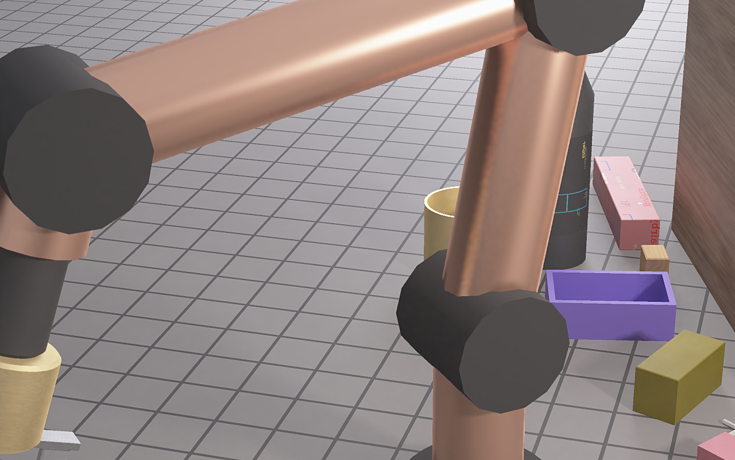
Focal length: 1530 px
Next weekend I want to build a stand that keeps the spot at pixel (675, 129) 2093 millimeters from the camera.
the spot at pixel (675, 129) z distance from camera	2051 millimeters
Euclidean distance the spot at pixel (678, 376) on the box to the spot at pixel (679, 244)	395 millimeters
